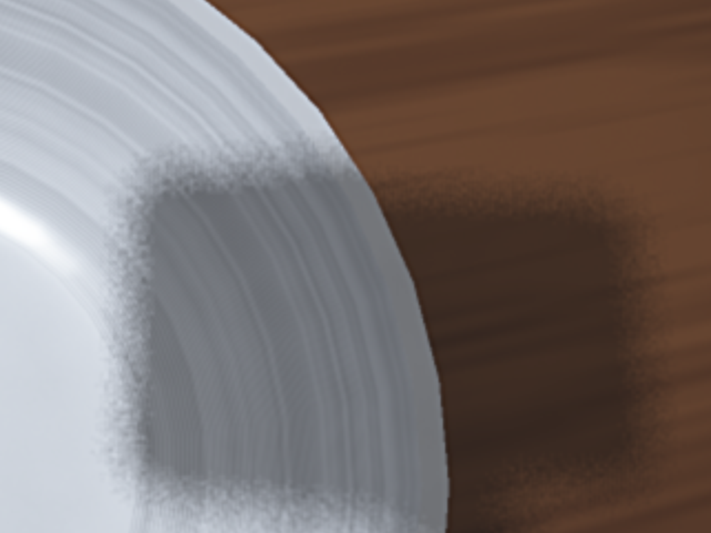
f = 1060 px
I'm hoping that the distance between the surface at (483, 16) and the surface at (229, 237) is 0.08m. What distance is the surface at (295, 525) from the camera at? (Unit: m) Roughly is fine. 0.12
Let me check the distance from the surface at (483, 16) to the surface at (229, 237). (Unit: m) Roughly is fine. 0.07
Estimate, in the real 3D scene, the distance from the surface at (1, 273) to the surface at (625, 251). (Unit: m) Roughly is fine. 0.09
